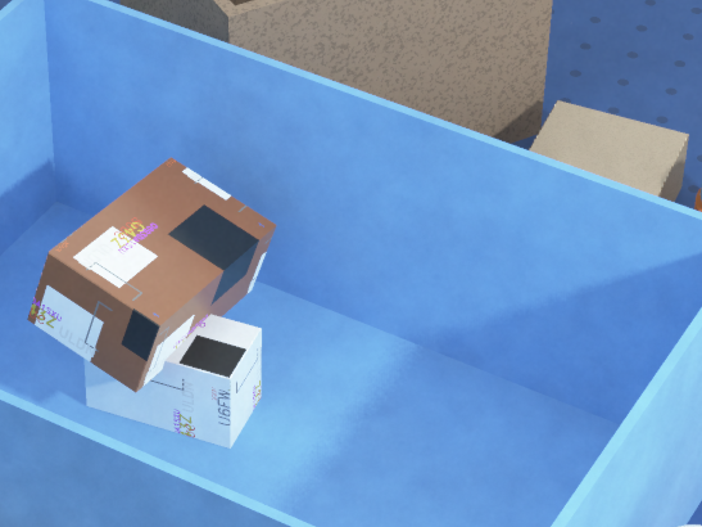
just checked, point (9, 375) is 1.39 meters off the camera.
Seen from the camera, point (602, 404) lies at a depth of 1.37 meters.
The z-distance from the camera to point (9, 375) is 1.39 meters.
